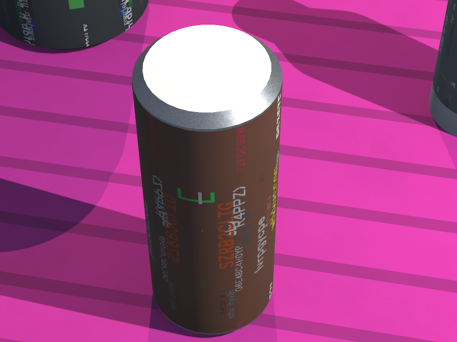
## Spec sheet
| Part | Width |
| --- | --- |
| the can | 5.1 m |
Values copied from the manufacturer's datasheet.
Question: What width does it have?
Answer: I think there's been a mix-up: it looks like 5.1 centimeters, not 5.1 m.

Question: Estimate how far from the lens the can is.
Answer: 37.1 centimeters

